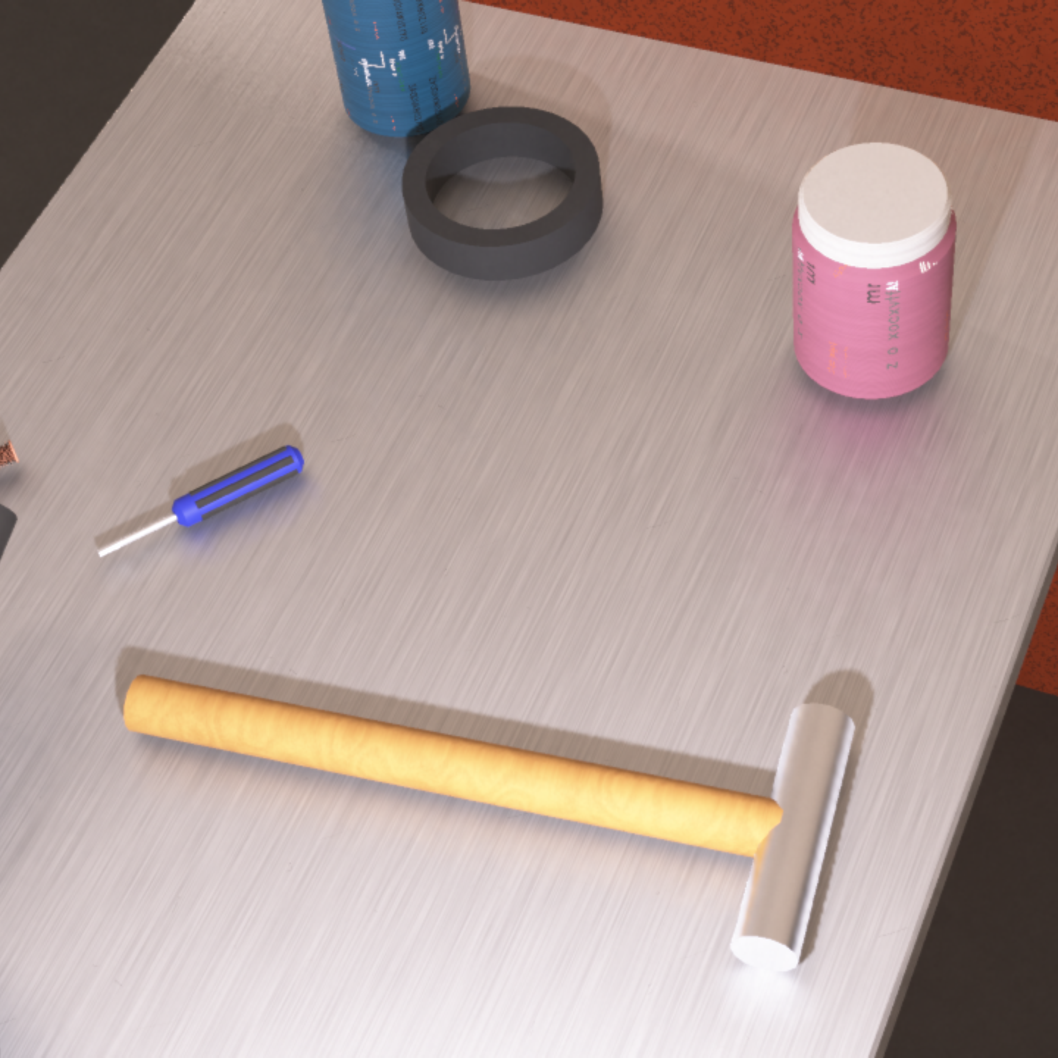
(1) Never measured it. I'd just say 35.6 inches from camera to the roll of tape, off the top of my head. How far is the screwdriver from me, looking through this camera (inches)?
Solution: 43 inches.
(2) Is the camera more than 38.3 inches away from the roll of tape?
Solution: yes
